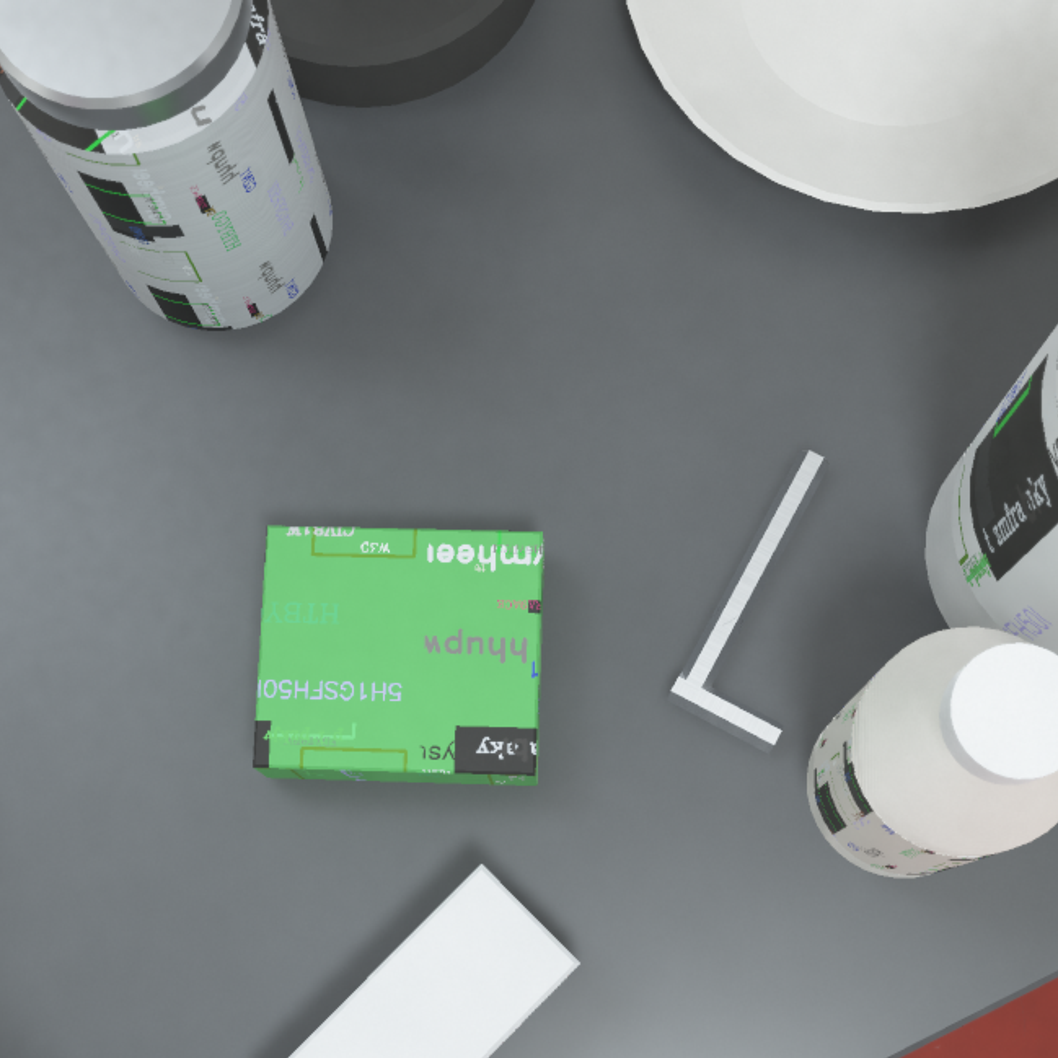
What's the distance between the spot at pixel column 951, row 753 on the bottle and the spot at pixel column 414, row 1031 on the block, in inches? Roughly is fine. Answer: Approximately 7 inches.
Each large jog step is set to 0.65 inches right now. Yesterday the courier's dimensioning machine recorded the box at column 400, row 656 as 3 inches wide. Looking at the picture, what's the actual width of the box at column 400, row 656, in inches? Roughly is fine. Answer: 3 inches wide.
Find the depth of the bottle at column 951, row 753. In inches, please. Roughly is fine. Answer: It's 15 inches away.
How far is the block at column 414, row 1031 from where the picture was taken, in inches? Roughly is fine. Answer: 18 inches.
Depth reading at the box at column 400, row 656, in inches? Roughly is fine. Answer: 19 inches from the camera.
